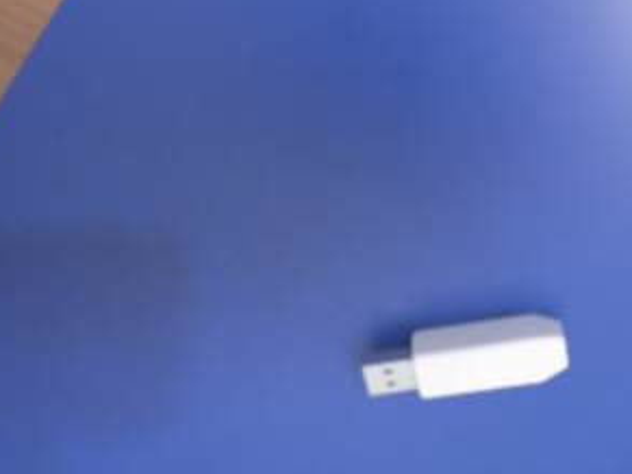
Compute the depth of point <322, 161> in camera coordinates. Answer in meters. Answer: 0.203
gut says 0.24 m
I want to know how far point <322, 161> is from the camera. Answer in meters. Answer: 0.203
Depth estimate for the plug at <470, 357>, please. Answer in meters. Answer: 0.207
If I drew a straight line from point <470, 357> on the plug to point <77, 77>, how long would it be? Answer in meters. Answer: 0.098
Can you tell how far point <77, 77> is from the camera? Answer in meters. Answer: 0.202
